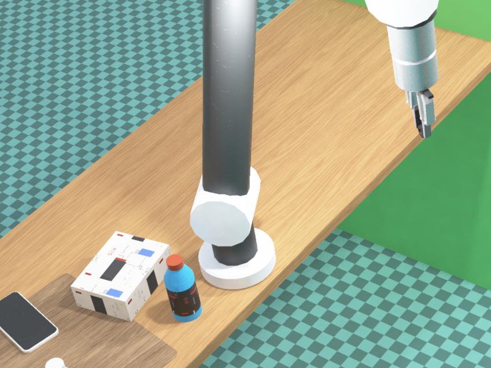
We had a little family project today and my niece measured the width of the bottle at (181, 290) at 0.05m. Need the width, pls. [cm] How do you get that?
Actual size ≈ 5.0 cm (given)
There's nothing to calculate: the width is 5.0 cm.
